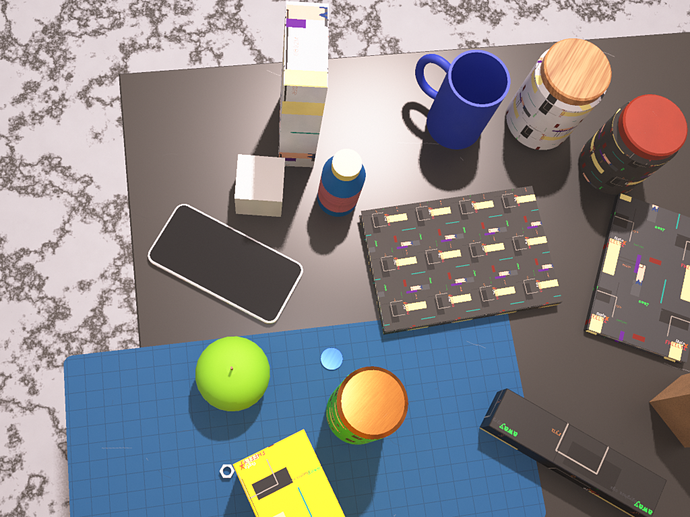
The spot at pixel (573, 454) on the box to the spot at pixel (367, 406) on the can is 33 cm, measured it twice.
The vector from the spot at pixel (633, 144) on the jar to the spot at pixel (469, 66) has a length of 26 cm.
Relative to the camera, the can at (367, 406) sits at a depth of 97 cm.
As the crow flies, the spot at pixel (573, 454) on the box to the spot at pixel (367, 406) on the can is 33 cm.
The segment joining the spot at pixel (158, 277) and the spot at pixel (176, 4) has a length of 178 cm.
